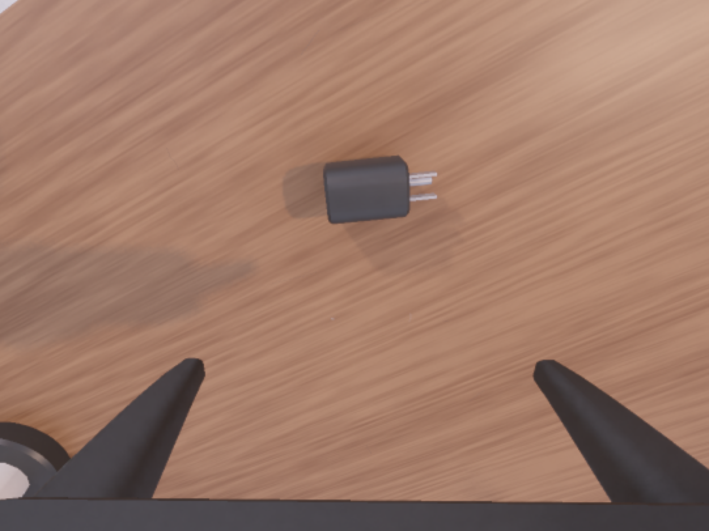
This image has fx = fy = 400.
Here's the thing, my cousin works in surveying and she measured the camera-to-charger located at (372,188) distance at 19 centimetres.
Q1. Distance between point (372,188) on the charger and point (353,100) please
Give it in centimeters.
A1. 5 centimetres

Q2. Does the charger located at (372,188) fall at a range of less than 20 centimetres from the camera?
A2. yes

